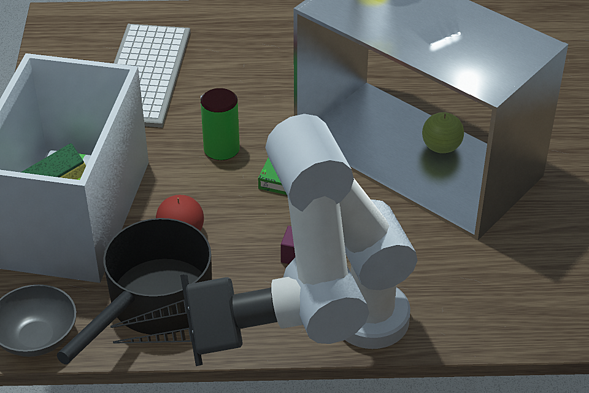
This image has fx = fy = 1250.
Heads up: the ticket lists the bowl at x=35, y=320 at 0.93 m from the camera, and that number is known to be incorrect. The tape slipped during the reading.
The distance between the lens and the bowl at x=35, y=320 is 1.99 m.
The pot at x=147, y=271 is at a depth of 2.07 m.
